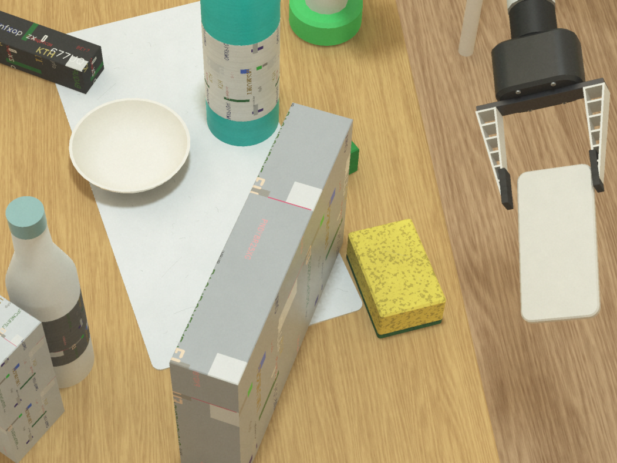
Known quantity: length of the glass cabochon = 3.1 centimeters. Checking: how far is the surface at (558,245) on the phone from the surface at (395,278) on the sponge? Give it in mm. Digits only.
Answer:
152
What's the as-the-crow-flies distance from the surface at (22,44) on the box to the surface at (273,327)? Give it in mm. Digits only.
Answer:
508
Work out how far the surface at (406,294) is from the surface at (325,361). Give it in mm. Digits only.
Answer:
97
